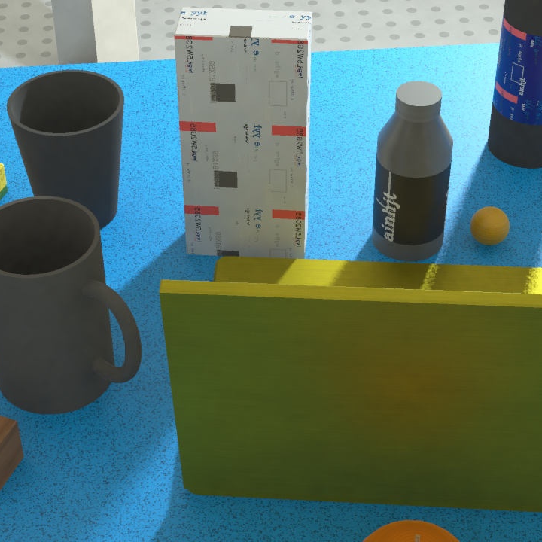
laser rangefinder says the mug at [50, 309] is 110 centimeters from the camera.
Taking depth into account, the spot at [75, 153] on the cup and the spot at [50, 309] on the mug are 23 centimeters apart.
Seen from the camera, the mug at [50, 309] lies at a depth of 110 centimeters.
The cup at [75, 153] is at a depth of 128 centimeters.
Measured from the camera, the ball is 131 centimeters away.
